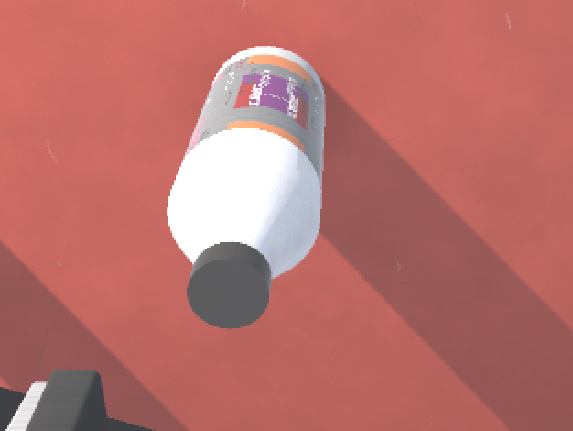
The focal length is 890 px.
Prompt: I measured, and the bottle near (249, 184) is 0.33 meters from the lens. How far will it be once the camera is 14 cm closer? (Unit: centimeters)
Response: 19

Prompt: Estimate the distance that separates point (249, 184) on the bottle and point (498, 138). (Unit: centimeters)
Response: 19.2

